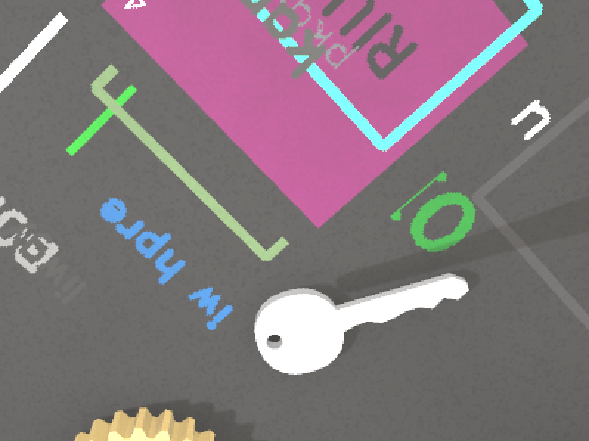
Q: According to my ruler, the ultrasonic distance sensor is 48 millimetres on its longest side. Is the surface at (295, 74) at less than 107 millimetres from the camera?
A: no
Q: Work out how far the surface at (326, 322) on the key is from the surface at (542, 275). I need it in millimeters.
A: 54
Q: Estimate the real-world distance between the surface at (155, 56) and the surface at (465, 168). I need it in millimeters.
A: 75
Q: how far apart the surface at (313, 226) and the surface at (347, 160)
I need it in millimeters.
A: 18
